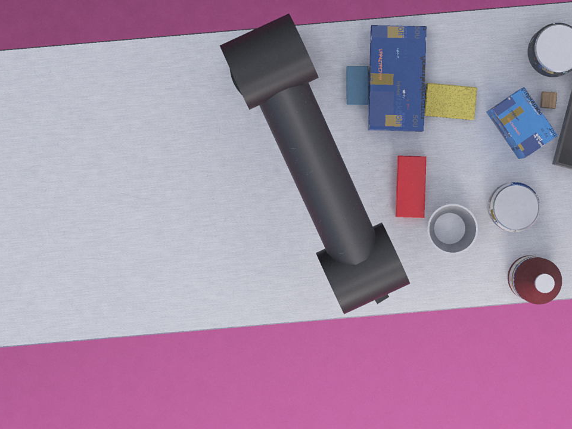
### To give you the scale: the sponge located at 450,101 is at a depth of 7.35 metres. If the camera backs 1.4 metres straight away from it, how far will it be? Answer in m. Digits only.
8.75

